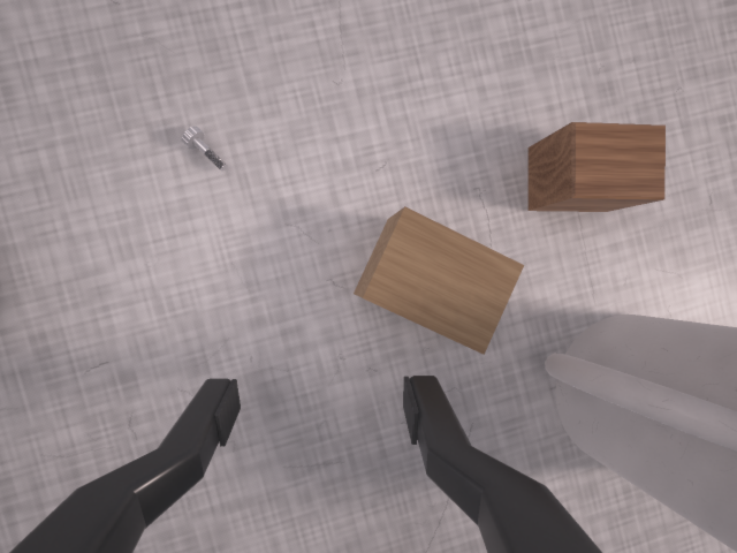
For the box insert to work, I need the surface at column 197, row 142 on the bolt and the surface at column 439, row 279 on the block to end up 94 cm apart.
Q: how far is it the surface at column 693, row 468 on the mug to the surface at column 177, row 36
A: Around 25.3 cm.
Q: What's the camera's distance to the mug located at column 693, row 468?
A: Around 11.9 cm.
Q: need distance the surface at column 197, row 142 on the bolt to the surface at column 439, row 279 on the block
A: Around 11.7 cm.
